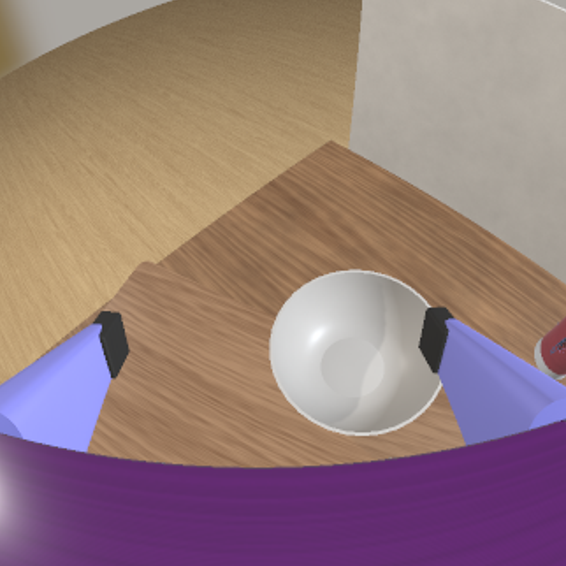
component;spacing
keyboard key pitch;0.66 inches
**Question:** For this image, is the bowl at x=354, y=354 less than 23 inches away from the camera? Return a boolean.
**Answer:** True

